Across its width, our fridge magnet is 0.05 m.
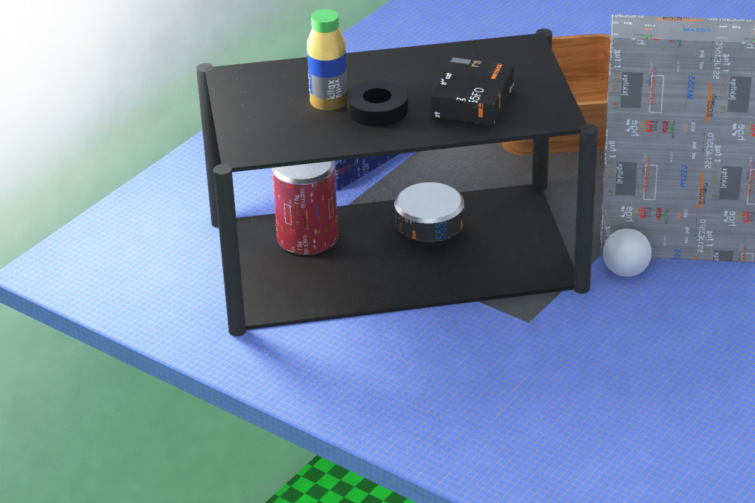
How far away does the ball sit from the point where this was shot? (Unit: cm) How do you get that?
Real span ≈ 5.5 cm
Edge pixels: (603, 252), (651, 252)
Span in the image = 651 - 603 = 48 px
Focal length ≈ 1890 px
Depth = focal length * real span / span in the image = 1890 * 5.5 / 48 = 216.6 cm
